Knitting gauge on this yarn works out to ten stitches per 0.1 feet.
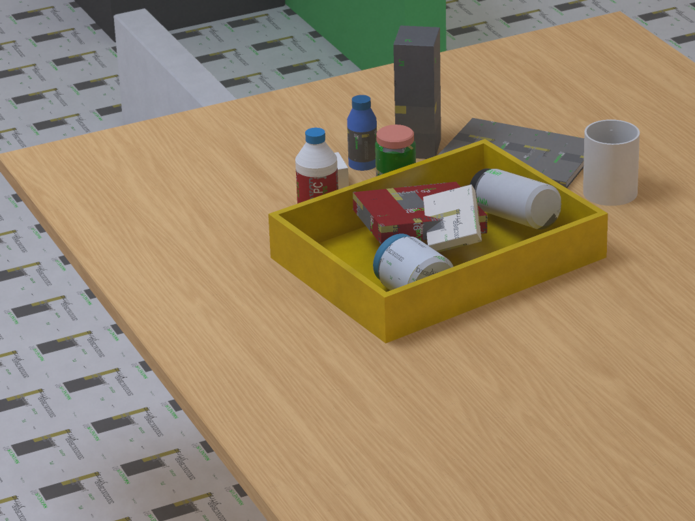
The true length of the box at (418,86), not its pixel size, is 0.7 feet.
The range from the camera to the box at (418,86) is 12.1 feet.
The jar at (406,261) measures 0.3 feet across.
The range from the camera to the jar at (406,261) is 10.9 feet.
